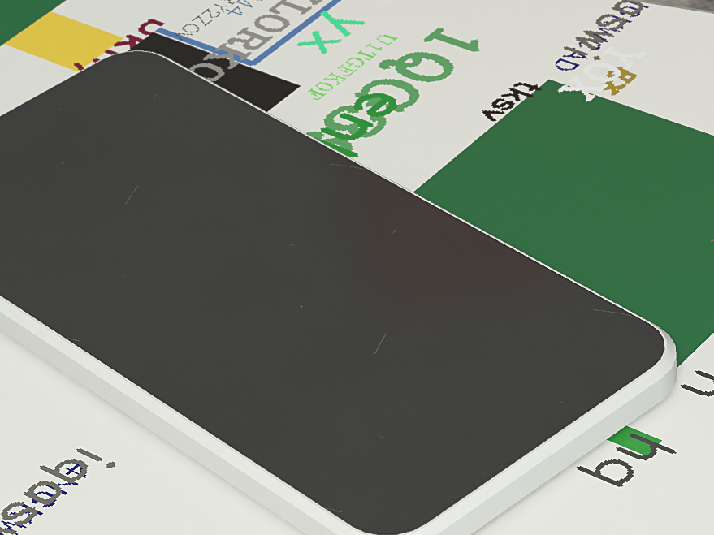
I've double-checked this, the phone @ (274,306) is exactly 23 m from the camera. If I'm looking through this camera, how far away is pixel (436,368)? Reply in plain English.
Pixel (436,368) sits about 22.3 inches away.
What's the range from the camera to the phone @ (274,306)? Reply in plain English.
I think there's been a mix-up: it looks like 23 inches, not 23 m.
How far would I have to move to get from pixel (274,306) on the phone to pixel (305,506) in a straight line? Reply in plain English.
Straight line: 2.2 inches.
